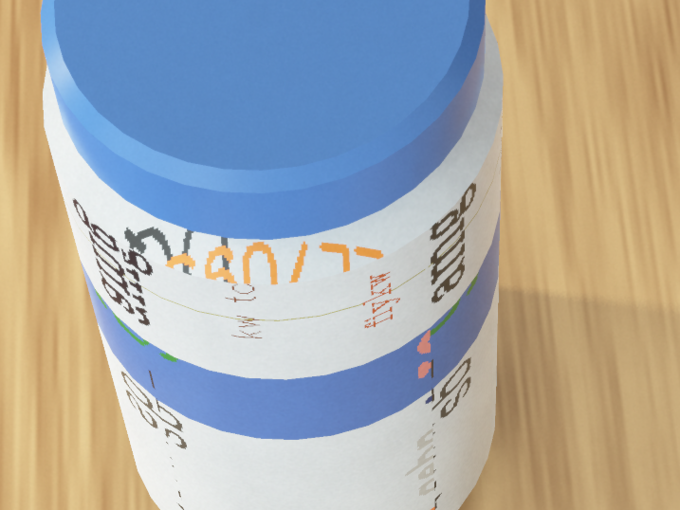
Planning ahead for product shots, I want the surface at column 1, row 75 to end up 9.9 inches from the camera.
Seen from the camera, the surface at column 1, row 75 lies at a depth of 17.6 inches.
